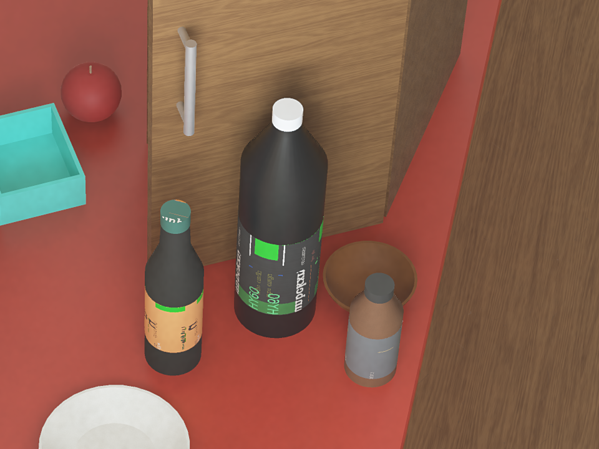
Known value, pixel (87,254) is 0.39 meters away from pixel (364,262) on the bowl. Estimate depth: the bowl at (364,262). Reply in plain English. That's 3.61 meters.
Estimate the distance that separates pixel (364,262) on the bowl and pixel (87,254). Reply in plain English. Straight line: 0.39 meters.
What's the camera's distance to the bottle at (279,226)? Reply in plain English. It's 3.35 meters away.
